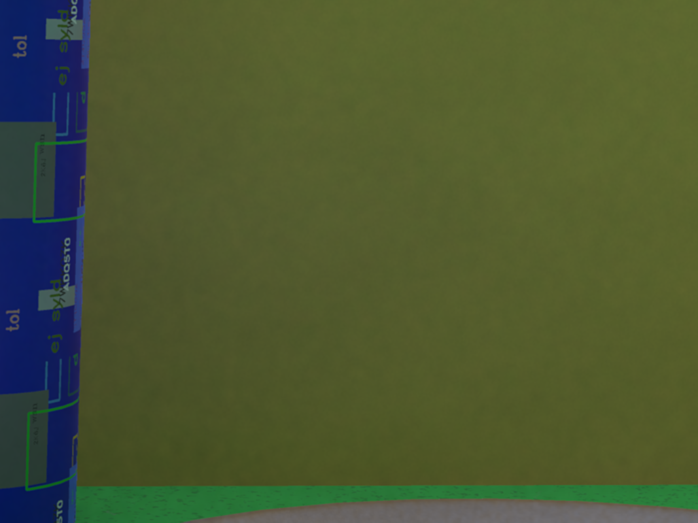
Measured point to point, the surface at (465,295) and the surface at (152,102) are 8.8 cm apart.
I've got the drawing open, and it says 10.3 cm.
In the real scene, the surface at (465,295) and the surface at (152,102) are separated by 10.3 cm, point to point.
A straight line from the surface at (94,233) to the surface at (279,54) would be 7 cm long.
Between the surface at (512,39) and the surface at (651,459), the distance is 12.8 cm.
